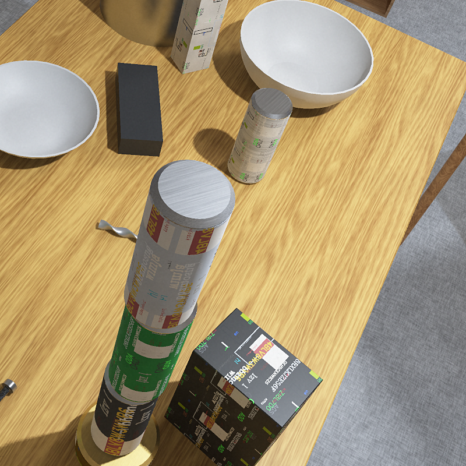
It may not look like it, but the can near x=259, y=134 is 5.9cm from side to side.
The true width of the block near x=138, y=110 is 6.8cm.
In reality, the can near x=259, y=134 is 5.9cm wide.
